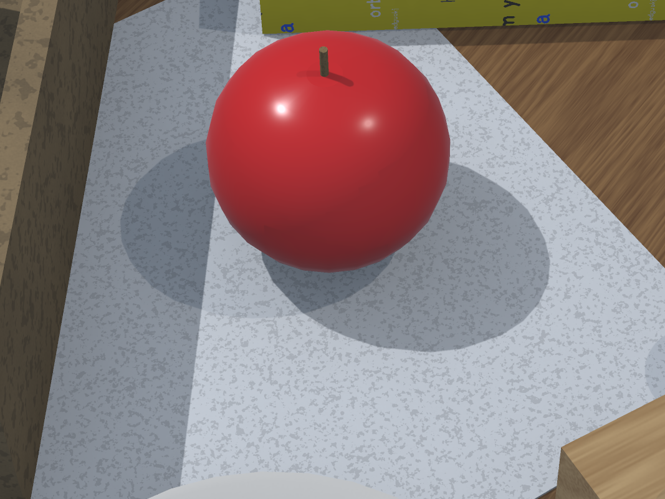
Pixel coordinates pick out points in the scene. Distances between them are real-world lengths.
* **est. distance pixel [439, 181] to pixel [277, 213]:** 51 millimeters
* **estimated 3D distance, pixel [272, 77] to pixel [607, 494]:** 158 millimeters
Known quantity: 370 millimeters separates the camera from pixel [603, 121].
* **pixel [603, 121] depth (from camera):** 370 millimeters
